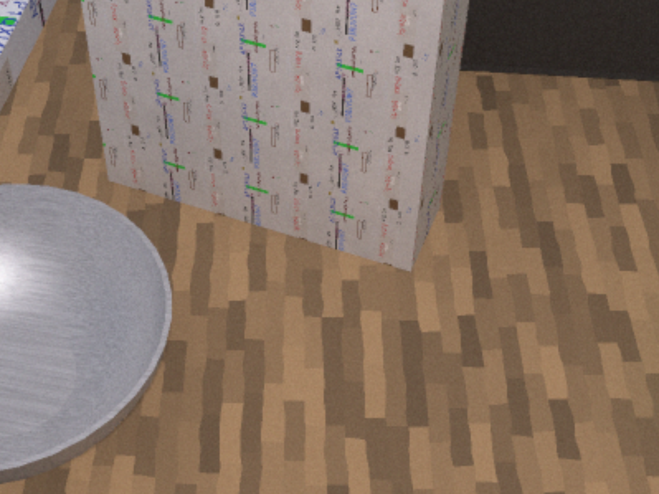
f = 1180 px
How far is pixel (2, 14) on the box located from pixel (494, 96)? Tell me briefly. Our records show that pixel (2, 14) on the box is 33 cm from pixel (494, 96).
From what you told me, 33 cm.
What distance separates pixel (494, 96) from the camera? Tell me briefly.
77.8 cm from the camera.
